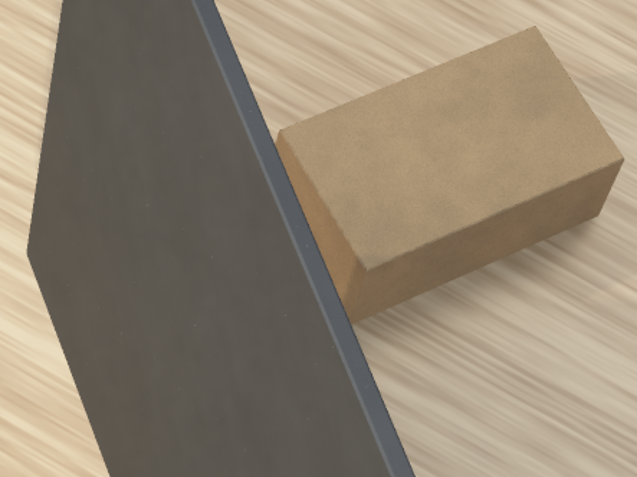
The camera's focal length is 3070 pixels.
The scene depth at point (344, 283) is 1.55 metres.
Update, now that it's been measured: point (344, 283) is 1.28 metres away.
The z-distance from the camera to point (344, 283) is 1.28 metres.
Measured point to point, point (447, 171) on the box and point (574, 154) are 0.06 metres apart.
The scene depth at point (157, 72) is 0.96 metres.
